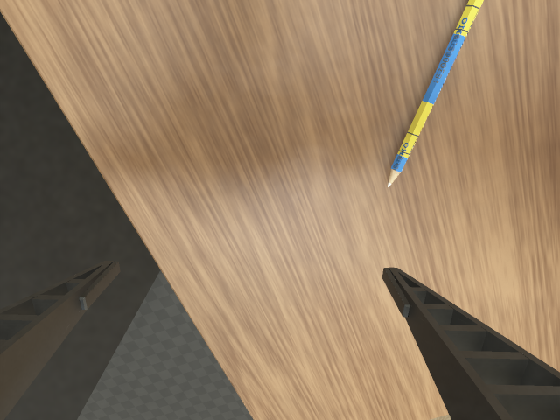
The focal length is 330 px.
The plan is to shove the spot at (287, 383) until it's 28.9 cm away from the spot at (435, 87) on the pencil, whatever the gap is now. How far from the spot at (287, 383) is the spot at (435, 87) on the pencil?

approx 23.8 cm

